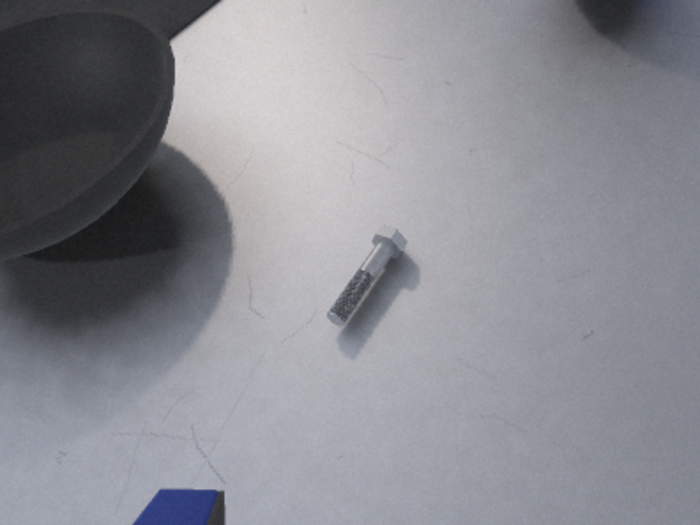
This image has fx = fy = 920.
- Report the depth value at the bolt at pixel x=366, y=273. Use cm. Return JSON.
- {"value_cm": 26.5}
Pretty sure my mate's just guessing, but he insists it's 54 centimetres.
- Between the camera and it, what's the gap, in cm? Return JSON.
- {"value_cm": 26.5}
